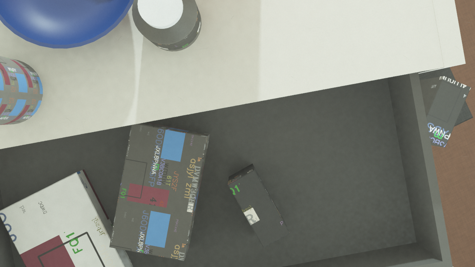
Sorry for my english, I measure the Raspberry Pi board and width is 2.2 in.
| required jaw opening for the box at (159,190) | 2.8 in. |
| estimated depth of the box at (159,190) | 26.5 in. |
